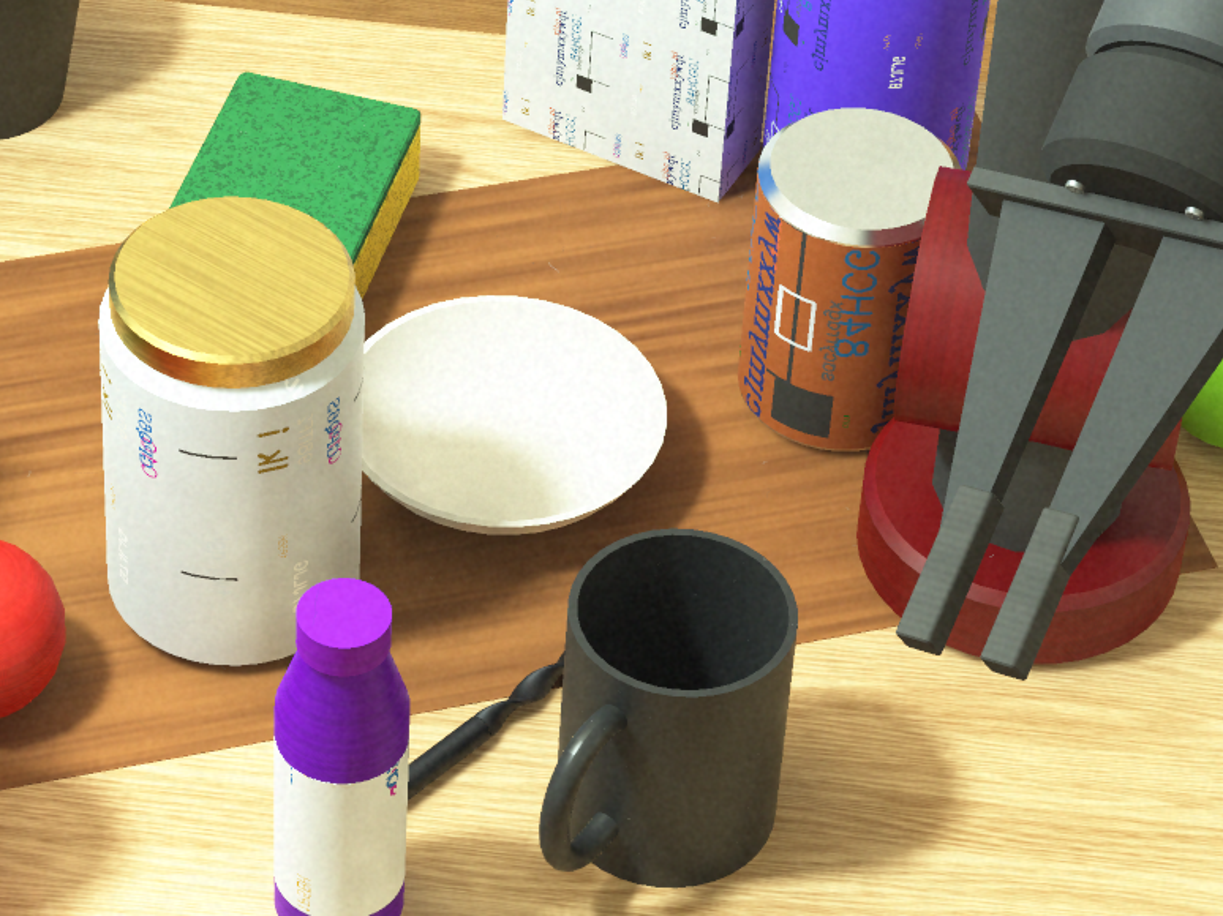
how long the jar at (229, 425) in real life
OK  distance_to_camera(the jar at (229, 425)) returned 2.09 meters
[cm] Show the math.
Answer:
Depth ≈ 209.0 cm (from the question)
Edges: (232, 198), (232, 664)
Span in pixels = 664 - 198 = 466 px
Focal length ≈ 4580 px
Physical span = depth * span in pixels / focal length = 209.0 * 466 / 4580 = 21.3 cm
